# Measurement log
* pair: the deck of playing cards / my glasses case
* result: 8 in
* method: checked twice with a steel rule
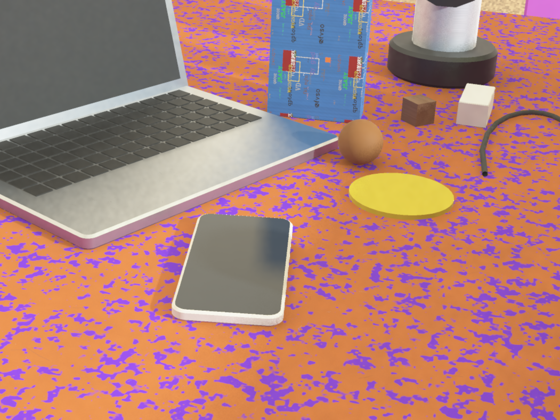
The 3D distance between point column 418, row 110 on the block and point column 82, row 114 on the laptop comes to 12.7 in.
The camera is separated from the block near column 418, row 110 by 39.9 in.
